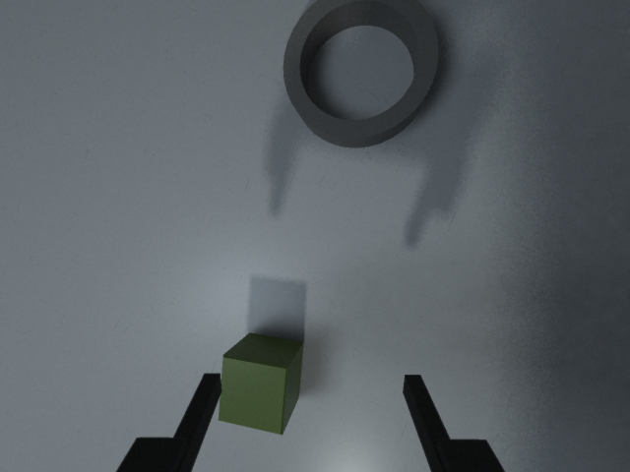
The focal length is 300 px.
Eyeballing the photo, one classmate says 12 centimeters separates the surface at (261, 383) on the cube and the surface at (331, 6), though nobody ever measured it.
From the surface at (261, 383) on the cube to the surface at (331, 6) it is 24.7 centimeters.
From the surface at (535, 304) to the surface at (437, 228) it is 7.9 centimeters.
